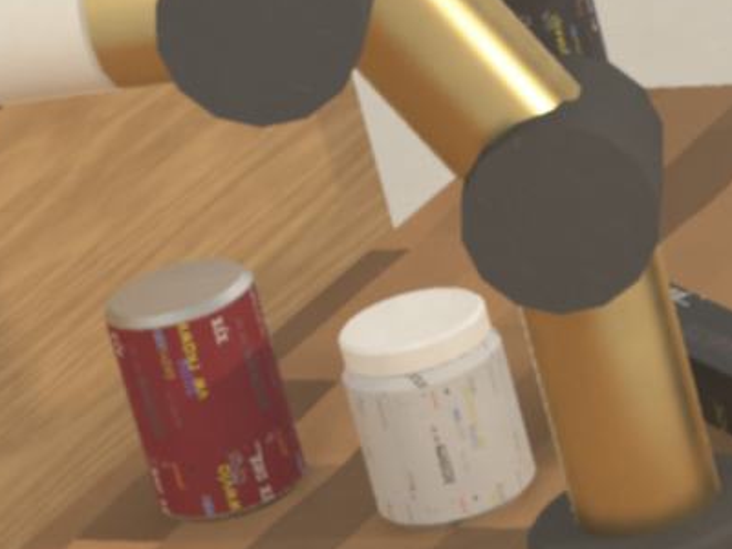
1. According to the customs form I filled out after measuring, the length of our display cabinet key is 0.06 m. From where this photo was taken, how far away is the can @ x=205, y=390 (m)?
2.6 m
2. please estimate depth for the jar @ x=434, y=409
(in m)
2.52 m
